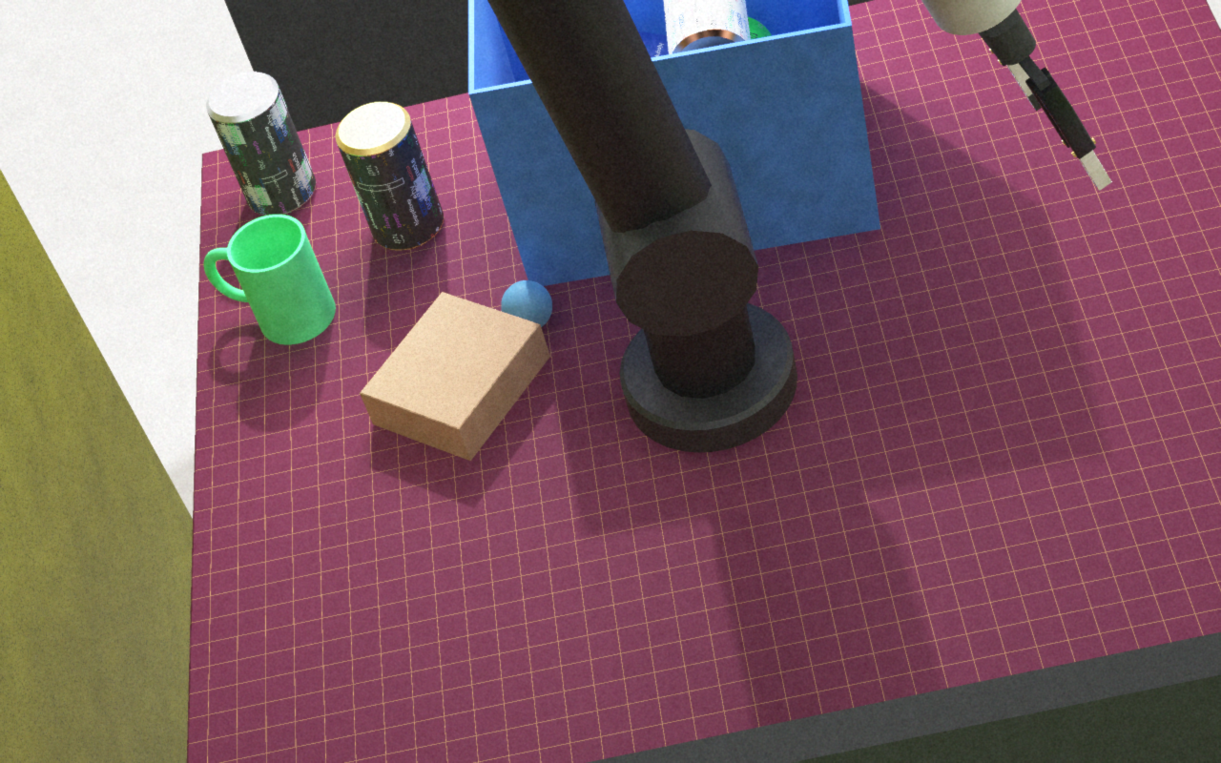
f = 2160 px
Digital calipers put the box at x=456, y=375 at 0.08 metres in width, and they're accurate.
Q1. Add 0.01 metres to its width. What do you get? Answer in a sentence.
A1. It works out to 0.09 metres.

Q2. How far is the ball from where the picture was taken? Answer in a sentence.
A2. Relative to the camera, the ball sits at a depth of 1.31 metres.

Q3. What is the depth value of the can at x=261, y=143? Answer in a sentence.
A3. Along the camera's viewing axis, the can at x=261, y=143 is 1.4 metres out.

